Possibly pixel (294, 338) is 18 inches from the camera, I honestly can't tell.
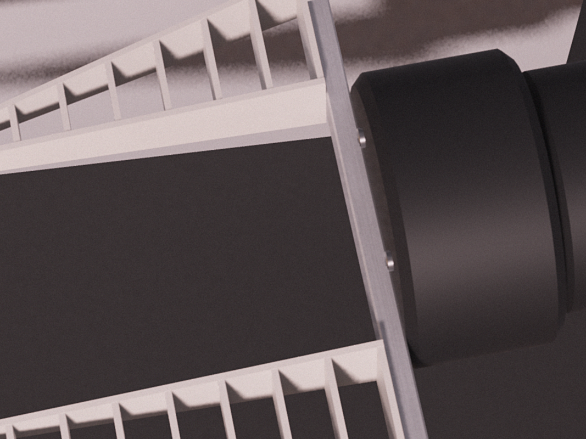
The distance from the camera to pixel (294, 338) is 34.2 inches.
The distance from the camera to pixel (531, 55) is 33.4 inches.
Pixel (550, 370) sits 34.1 inches from the camera.
